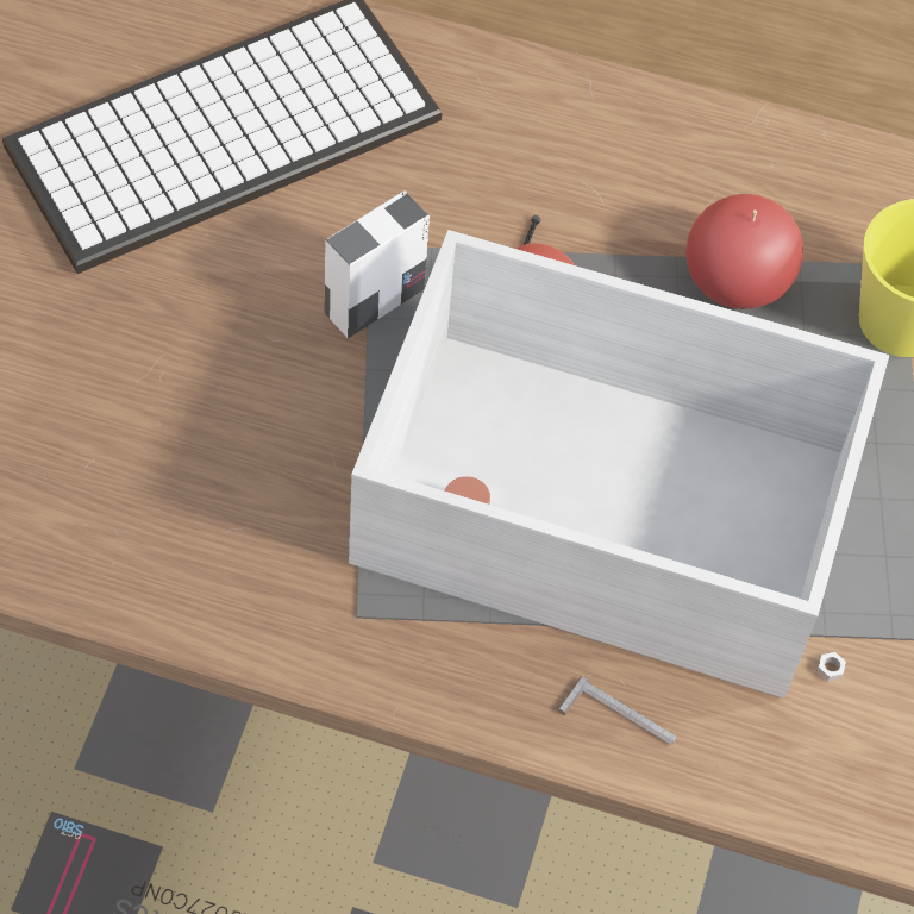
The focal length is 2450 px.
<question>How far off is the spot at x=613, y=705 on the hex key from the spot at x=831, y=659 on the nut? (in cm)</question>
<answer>Roughly 15 centimeters in a straight line.</answer>
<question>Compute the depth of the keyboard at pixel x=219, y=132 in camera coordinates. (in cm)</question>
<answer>The depth is 181 centimeters.</answer>
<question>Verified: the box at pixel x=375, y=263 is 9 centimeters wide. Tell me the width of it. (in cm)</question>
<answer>You said it's 9 centimeters.</answer>
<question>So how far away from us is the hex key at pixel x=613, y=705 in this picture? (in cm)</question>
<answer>168 centimeters.</answer>
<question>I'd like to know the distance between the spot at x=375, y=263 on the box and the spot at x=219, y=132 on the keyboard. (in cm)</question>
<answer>It comes to 21 centimeters.</answer>
